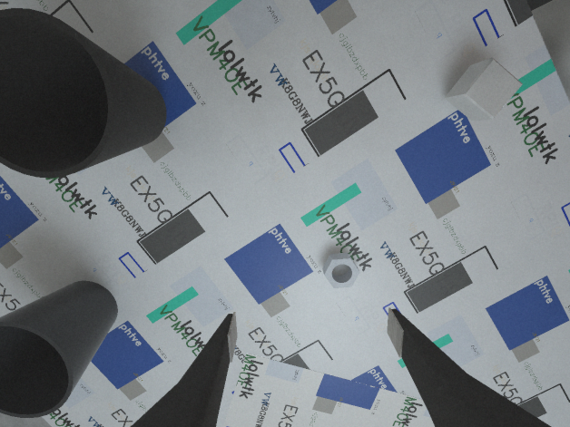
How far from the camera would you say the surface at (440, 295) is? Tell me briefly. Roughly 28.5 centimeters.
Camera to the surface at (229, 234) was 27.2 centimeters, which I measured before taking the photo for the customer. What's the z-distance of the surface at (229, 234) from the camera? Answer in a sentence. I'll go with the given 27.2 centimeters.
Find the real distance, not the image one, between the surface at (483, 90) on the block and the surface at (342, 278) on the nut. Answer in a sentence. I get 17.2 centimeters.
